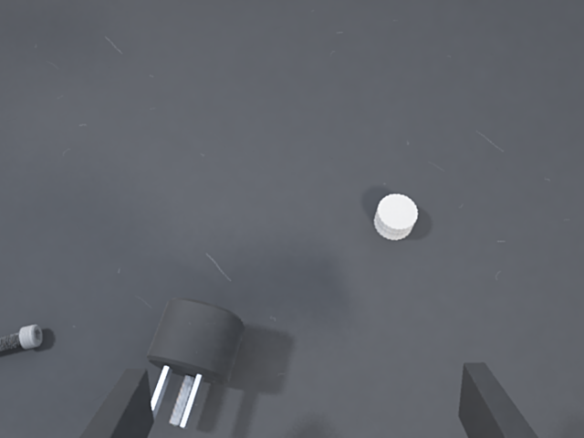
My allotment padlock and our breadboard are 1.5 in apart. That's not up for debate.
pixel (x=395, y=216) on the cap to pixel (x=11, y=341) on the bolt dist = 6.9 in
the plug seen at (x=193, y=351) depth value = 6.7 in
